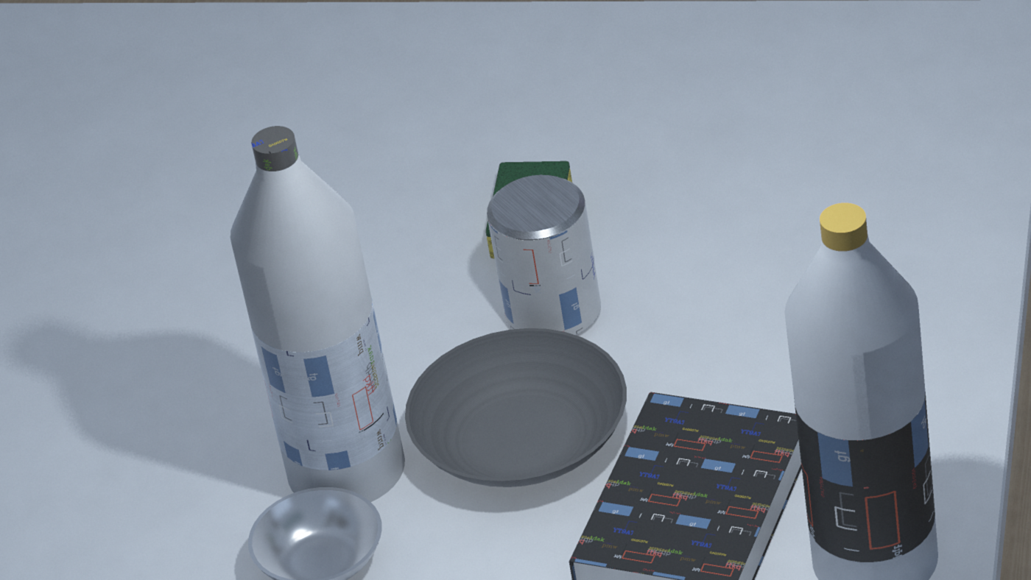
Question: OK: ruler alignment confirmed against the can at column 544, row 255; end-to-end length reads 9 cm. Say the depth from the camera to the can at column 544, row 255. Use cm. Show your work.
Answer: Real size ≈ 9.0 cm, as given
Edge pixels: (531, 176), (554, 330)
Apparent size = √((554 - 531)² + (330 - 176)²) = 156 px
Focal length ≈ 3650 px
Distance from the camera = focal length × real size / apparent size = 3650 × 9.0 / 156 = 210.6 cm
